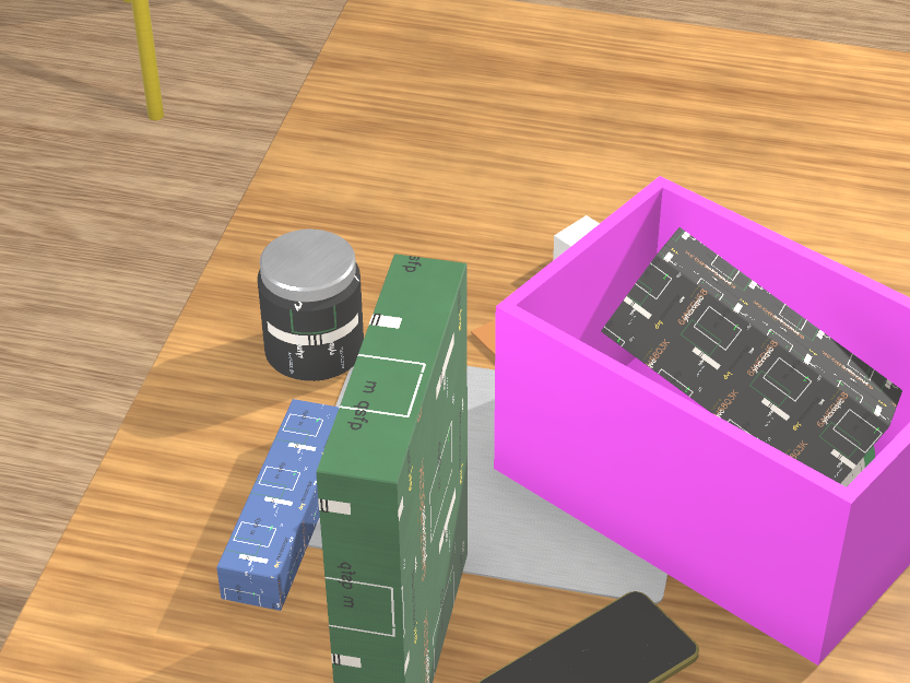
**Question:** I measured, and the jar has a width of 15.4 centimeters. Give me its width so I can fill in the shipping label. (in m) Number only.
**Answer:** 0.154

